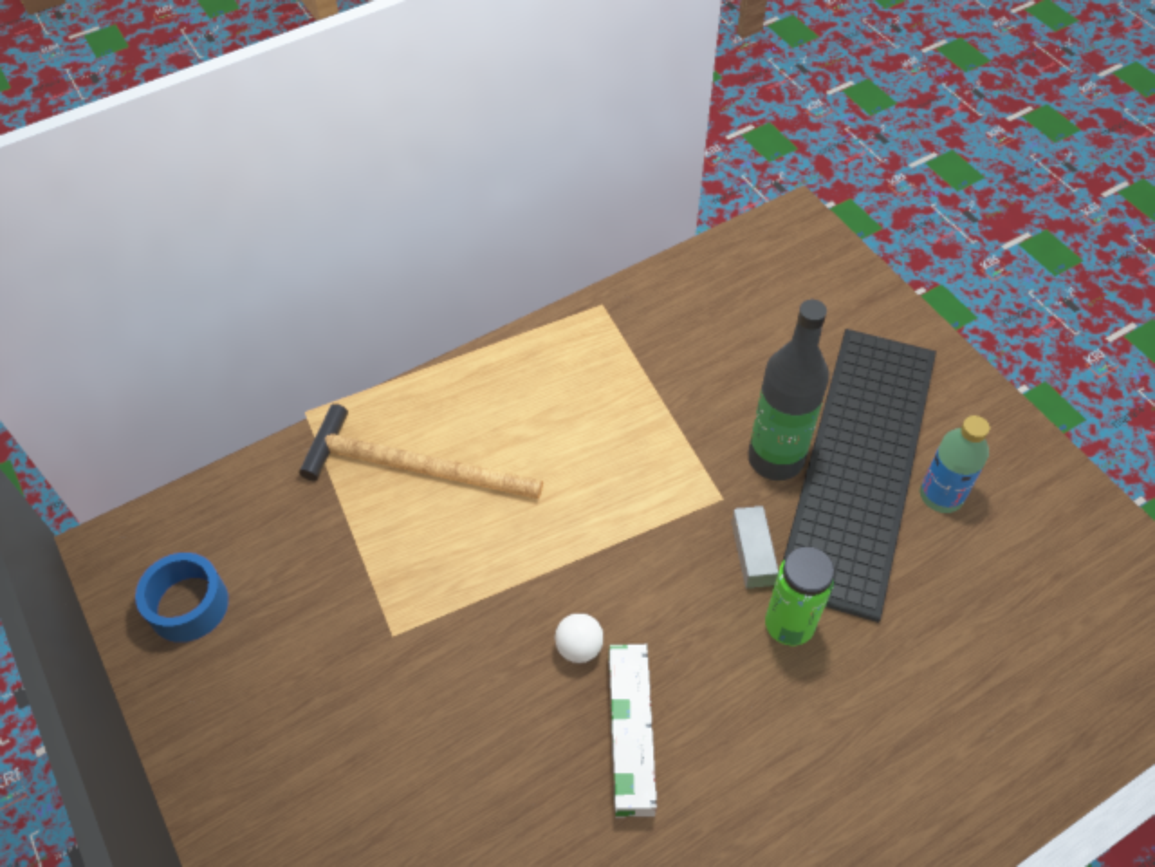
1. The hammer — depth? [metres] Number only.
1.45
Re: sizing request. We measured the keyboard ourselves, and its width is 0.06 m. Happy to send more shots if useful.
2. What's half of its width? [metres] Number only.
0.03
